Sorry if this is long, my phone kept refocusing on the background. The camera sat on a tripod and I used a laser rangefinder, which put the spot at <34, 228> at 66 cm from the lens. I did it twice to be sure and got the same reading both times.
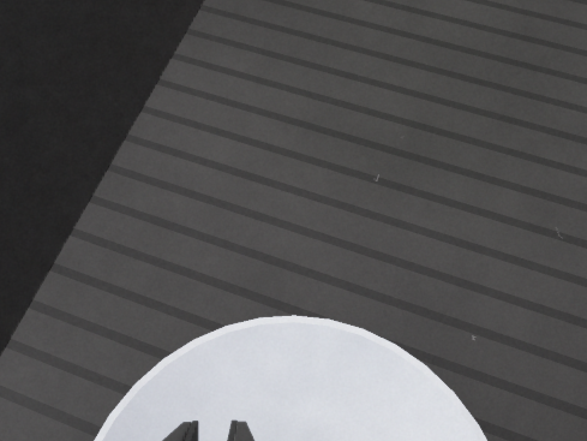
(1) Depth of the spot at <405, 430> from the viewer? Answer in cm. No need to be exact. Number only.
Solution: 20
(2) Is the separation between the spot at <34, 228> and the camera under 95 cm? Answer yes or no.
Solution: Yes.
